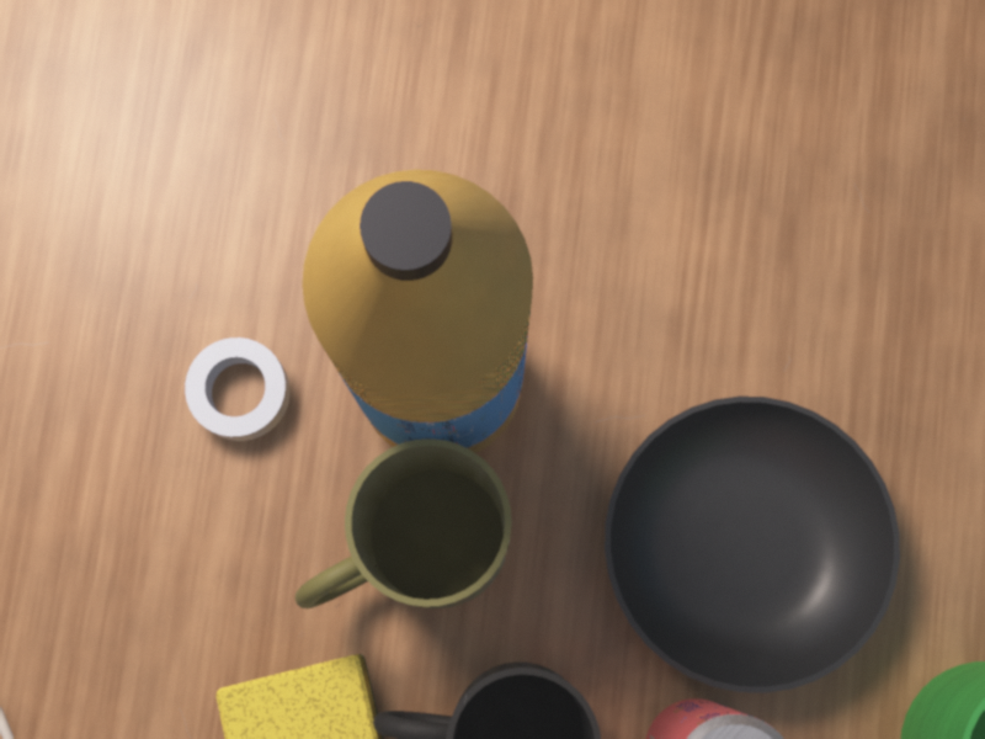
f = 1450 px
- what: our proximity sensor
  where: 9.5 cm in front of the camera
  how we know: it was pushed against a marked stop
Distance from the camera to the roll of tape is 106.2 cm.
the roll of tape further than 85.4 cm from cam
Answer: Yep
